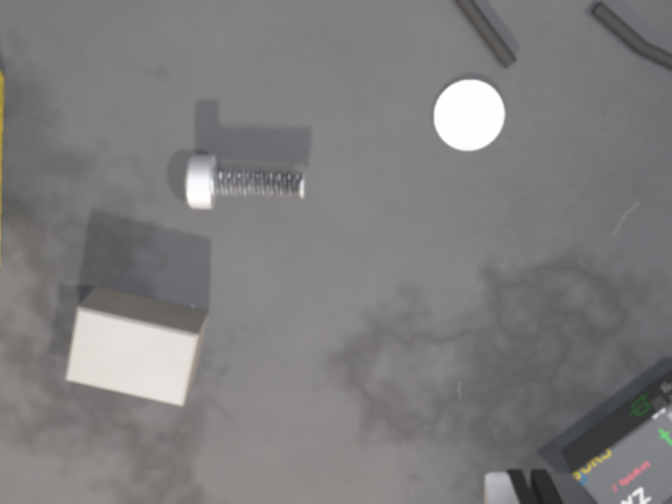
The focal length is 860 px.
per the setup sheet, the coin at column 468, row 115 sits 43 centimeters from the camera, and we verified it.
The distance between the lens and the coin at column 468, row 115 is 43 centimeters.
